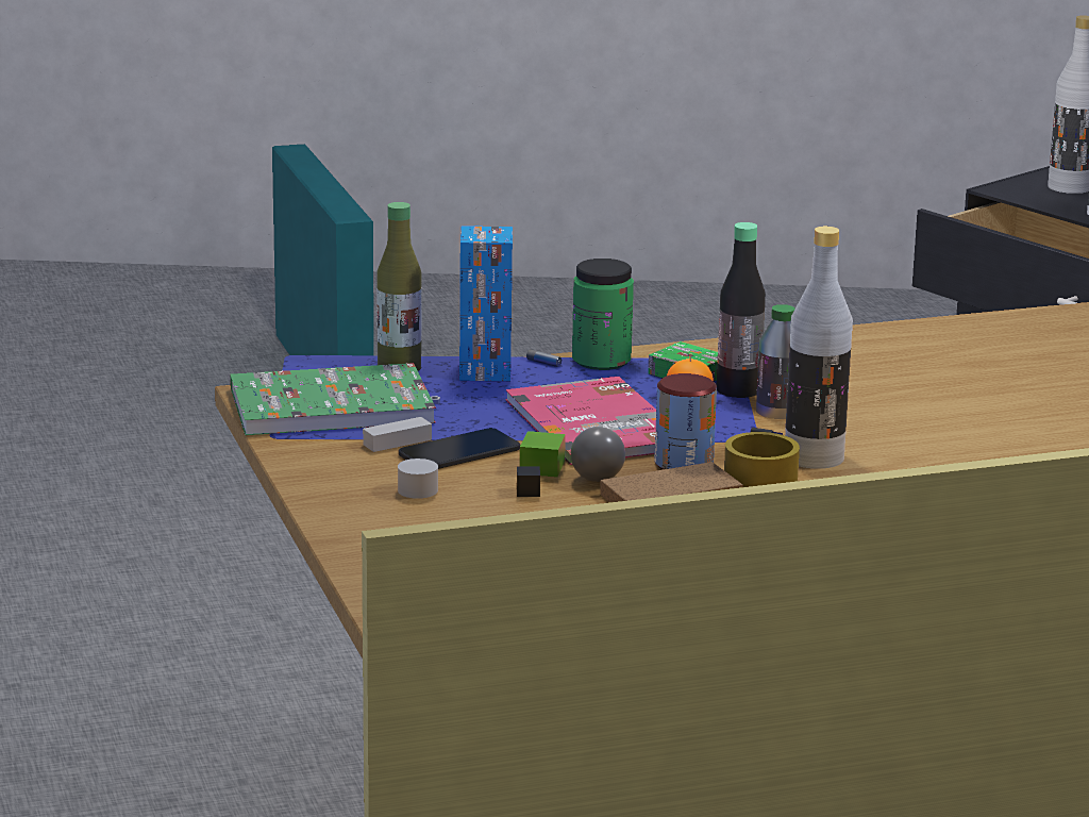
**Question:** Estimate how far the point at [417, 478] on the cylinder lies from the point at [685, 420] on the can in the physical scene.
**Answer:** About 1.1ft, straight-line.

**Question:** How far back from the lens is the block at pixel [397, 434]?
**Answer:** Roughly 11.2ft from the viewpoint.

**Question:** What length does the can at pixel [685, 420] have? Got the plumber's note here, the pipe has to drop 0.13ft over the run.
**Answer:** That's around 0.4ft.

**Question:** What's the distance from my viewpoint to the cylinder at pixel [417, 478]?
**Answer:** It's 10.7ft away.

